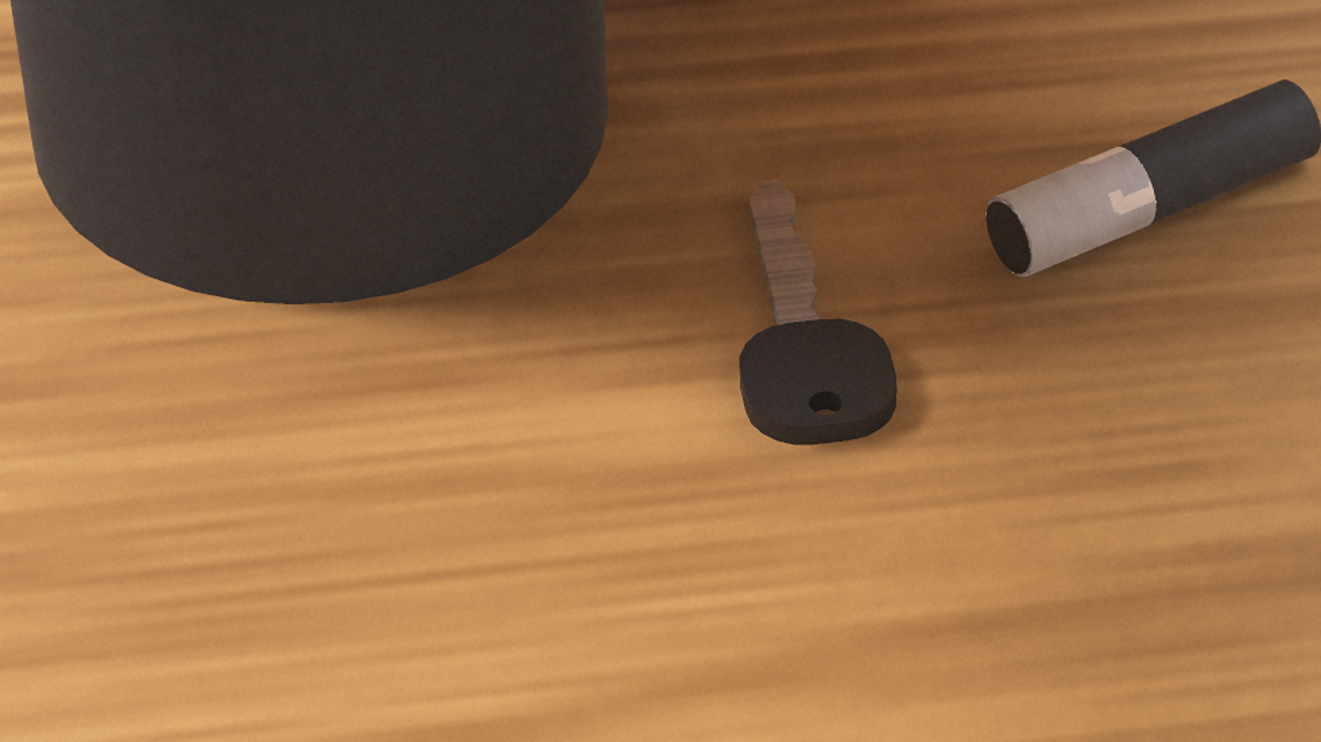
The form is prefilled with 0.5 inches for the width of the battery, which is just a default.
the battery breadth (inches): 0.4
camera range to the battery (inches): 20.8
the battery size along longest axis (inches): 1.8
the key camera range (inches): 20.2
